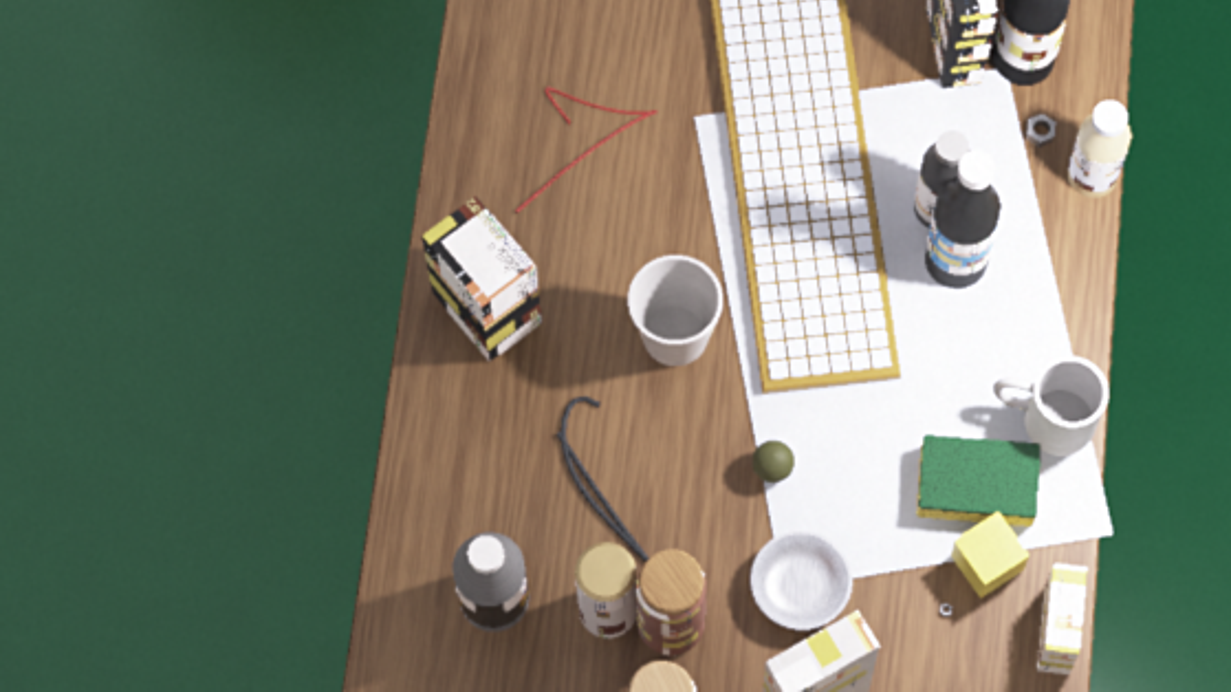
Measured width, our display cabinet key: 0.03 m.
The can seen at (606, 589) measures 0.05 m across.
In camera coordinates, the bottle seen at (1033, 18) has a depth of 3.07 m.
